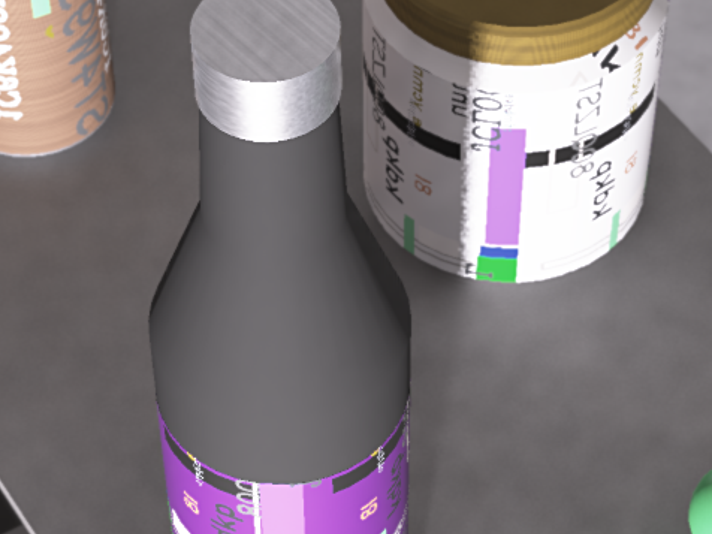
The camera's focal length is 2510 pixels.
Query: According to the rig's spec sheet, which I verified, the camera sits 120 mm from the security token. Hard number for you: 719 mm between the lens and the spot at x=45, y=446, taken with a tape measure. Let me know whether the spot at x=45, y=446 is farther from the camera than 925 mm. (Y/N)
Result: N
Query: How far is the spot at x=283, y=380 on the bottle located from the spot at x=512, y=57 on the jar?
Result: 167 mm
